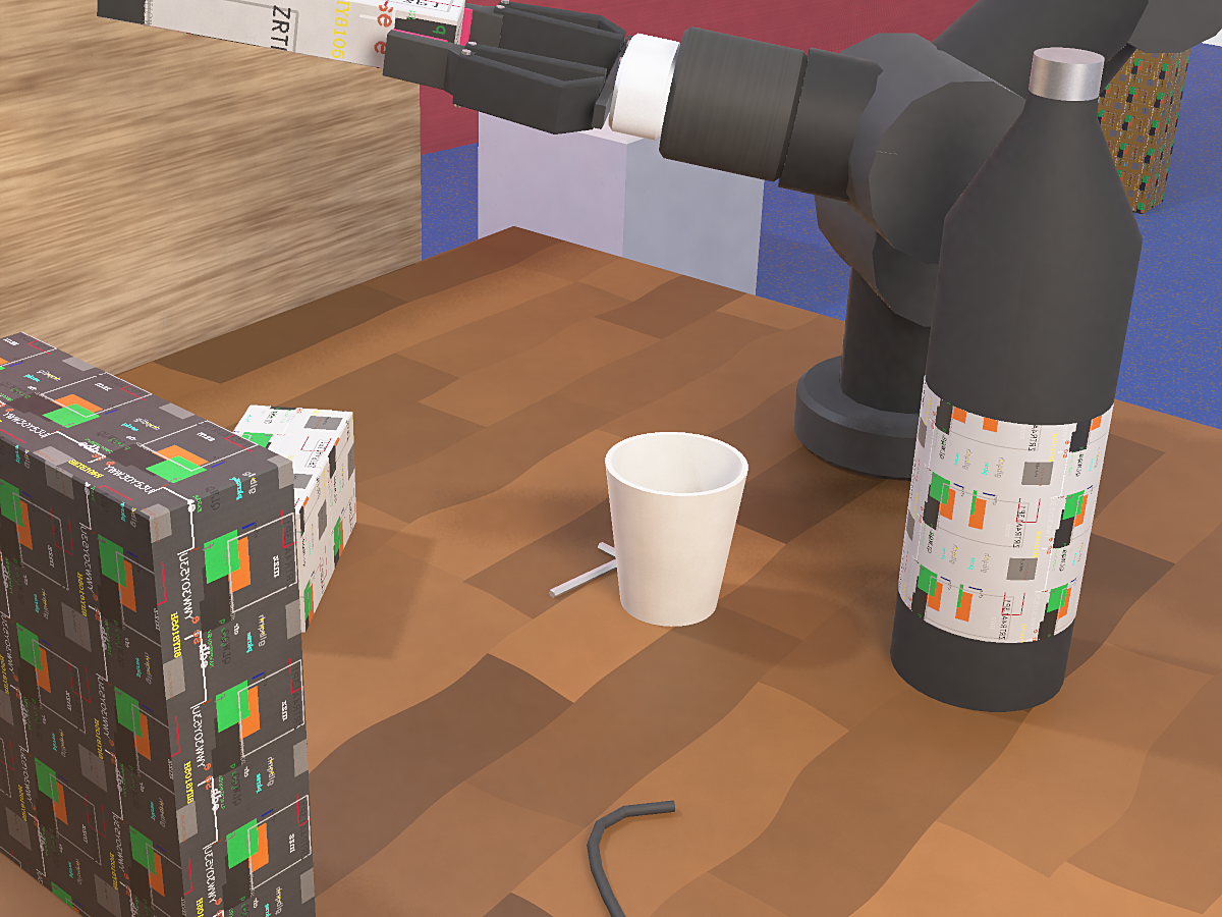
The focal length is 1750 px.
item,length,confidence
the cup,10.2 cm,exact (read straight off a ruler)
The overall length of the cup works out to 10.2 cm.
